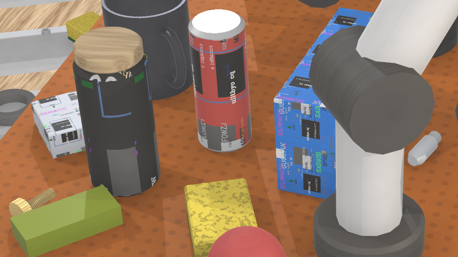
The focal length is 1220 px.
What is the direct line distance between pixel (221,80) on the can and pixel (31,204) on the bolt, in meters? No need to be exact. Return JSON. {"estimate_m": 0.21}
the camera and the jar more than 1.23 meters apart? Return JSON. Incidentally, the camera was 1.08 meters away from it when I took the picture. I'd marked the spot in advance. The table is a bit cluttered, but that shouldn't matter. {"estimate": false}
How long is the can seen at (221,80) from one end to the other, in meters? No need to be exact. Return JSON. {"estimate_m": 0.14}
